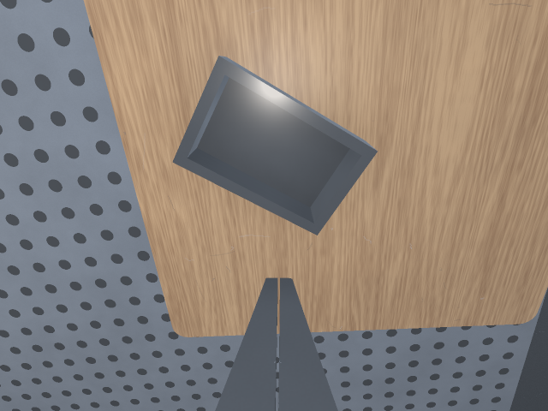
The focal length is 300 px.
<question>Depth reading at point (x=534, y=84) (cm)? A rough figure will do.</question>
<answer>21 centimetres</answer>
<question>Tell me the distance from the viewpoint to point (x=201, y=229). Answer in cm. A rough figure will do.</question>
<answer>26 centimetres</answer>
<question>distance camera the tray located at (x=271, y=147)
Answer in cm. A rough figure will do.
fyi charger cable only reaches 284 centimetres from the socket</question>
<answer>22 centimetres</answer>
